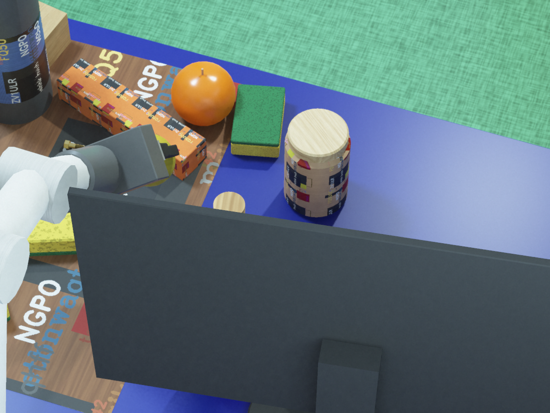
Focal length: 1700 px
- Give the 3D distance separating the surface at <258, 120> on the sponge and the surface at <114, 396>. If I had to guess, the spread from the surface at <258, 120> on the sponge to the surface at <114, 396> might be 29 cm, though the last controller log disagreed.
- 39 cm
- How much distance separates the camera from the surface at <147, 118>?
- 200 cm
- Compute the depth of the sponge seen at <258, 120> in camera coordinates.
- 201 cm
